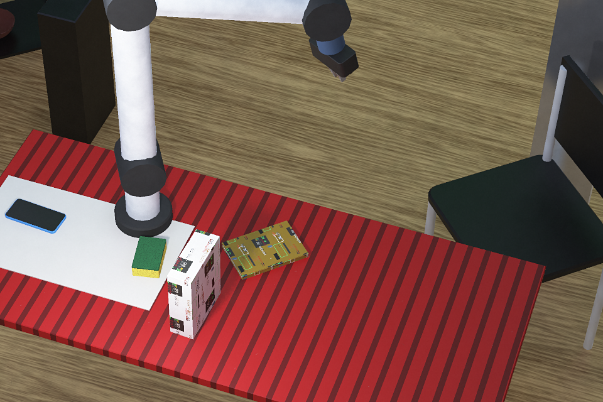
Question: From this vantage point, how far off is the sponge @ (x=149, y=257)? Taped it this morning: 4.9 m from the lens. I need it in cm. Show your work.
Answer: Distance = 490.0 cm (from the question)
Answer: 490.0 cm
